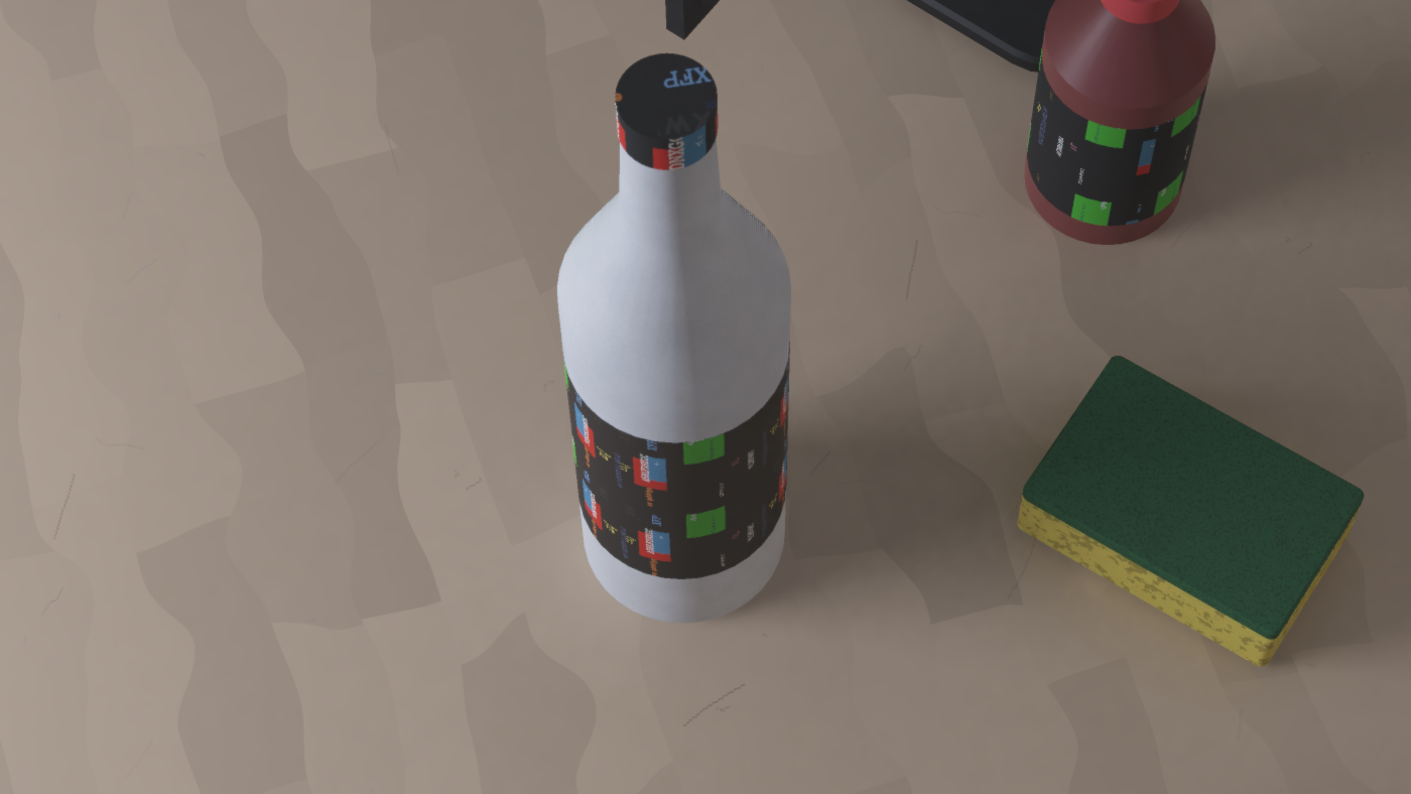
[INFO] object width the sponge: 2.9 inches.
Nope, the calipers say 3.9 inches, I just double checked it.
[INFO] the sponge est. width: 3.9 inches.
